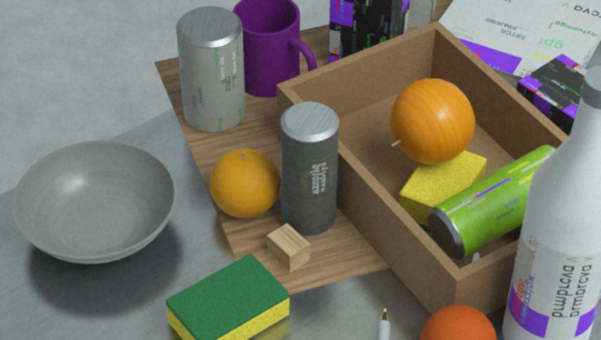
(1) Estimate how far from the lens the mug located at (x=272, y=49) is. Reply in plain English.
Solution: It's about 127 centimetres away.
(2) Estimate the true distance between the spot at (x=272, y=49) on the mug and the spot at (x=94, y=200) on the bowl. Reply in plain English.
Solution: Approximately 24 centimetres.
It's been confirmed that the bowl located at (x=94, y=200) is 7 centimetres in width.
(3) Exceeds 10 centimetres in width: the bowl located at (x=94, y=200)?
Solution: Nope
